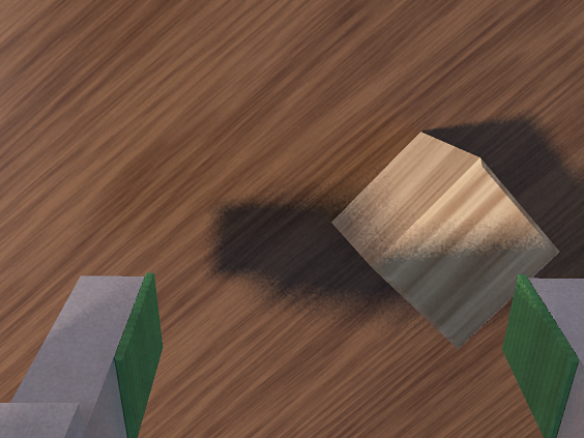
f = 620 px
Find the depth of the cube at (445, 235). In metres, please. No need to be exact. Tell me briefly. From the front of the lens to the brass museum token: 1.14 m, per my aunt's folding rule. The z-distance from the camera to the cube at (445, 235) is 0.14 m.
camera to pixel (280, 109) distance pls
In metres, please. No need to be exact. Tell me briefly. The camera is separated from pixel (280, 109) by 0.16 m.
